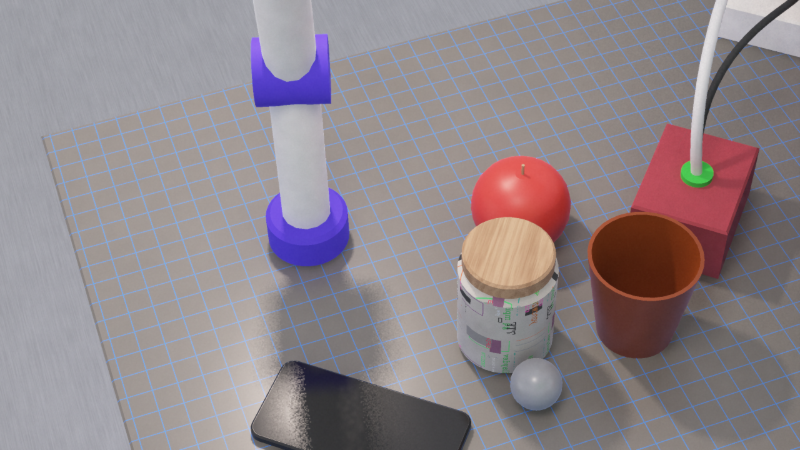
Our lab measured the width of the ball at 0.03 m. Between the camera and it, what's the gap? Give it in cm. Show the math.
Physical size = 3.0 cm (from the question)
Endpoints: (517, 365), (554, 403)
Size in pixels = √((554 - 517)² + (403 - 365)²) = 53 px
Focal length ≈ 1510 px
Distance from the camera = focal length · physical size / size in pixels = 1510 · 3.0 / 53 = 85.5 cm
